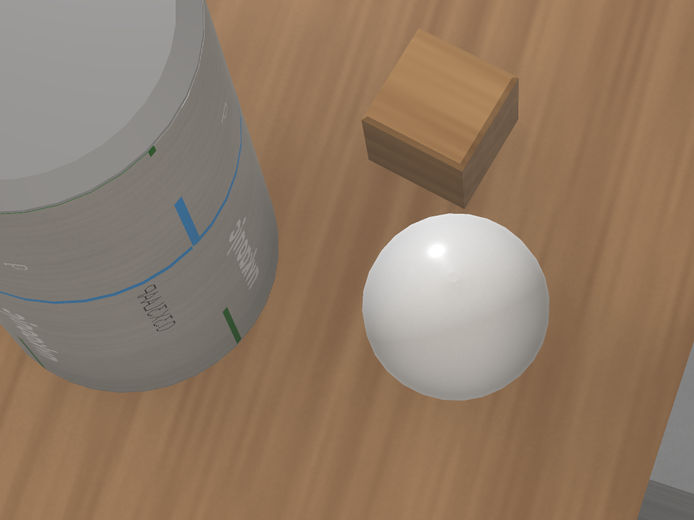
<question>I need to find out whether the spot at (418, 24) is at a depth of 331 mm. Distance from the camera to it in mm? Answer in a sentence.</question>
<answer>Seen from the camera, the spot at (418, 24) lies at a depth of 457 mm.</answer>
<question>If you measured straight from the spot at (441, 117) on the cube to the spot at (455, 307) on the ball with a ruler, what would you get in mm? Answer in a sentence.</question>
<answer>From the spot at (441, 117) on the cube to the spot at (455, 307) on the ball it is 50 mm.</answer>
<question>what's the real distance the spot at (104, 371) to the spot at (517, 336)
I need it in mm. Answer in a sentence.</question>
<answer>The vector from the spot at (104, 371) to the spot at (517, 336) has a length of 88 mm.</answer>
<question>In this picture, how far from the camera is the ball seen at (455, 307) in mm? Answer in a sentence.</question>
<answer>The camera is separated from the ball seen at (455, 307) by 393 mm.</answer>
